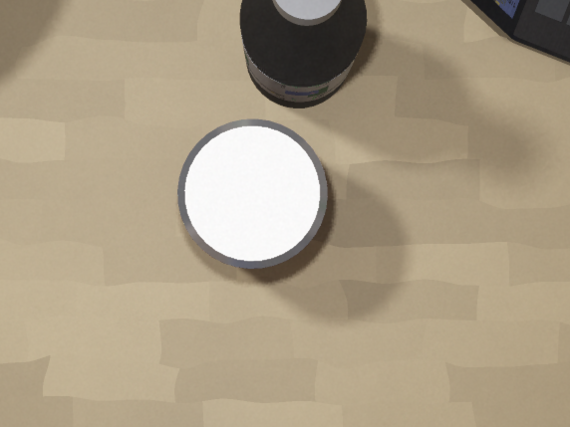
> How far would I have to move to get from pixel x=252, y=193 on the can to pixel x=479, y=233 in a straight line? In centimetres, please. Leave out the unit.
17
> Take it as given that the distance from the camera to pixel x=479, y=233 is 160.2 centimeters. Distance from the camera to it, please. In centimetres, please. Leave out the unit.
160.2
